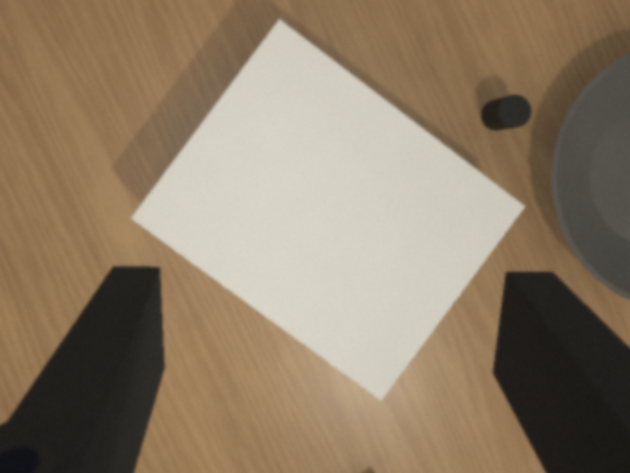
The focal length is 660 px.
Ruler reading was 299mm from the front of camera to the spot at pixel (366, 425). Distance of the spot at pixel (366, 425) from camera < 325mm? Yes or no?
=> yes
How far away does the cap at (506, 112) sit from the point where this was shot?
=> ~271mm
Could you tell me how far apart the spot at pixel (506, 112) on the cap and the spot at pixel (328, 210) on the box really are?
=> ~88mm
